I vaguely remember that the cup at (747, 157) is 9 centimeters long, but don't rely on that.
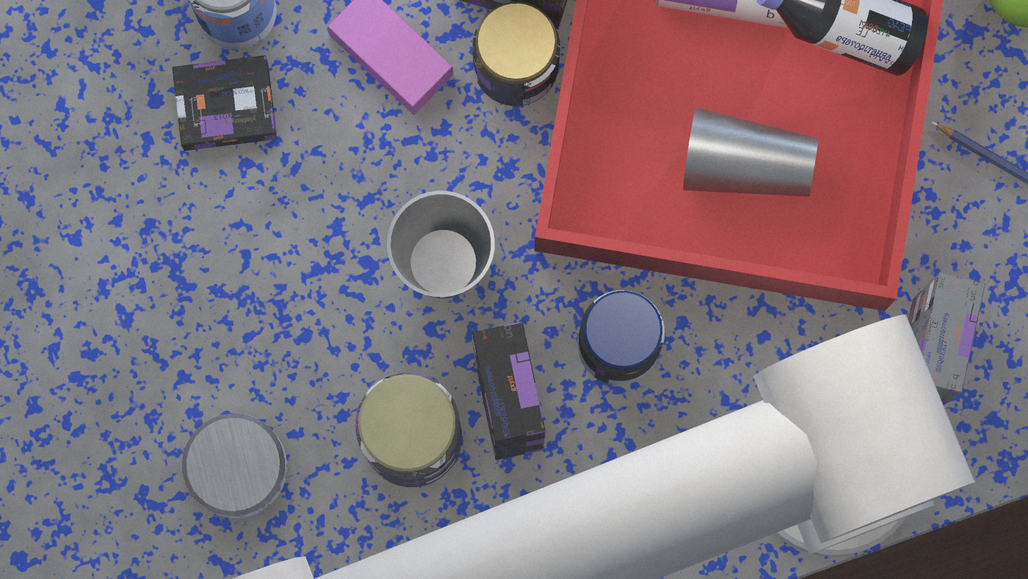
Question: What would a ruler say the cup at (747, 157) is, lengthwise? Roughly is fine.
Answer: 10 centimeters.

